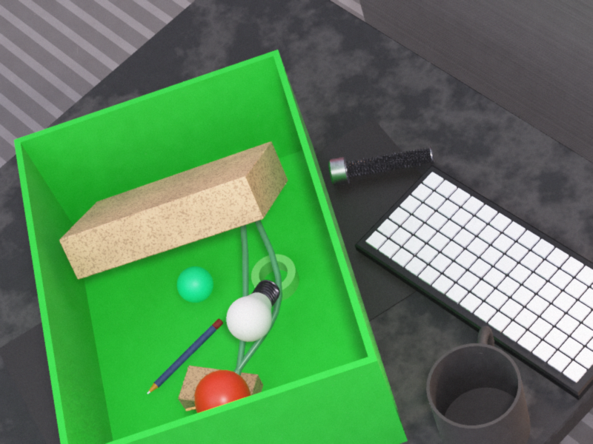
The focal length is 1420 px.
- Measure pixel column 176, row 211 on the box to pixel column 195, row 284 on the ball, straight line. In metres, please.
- 0.13 m
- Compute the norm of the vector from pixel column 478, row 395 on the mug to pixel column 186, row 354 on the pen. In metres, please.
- 0.32 m
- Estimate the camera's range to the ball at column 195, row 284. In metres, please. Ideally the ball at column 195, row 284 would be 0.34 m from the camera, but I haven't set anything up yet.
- 1.53 m
